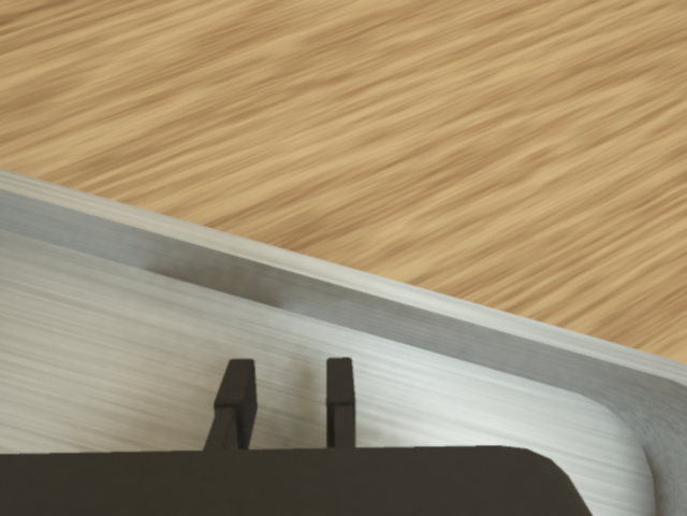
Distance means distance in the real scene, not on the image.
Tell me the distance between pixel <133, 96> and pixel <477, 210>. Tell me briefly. My estimate is 13.2 cm.
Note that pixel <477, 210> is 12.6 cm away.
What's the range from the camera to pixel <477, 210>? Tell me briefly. Based on your figure, 12.6 cm.
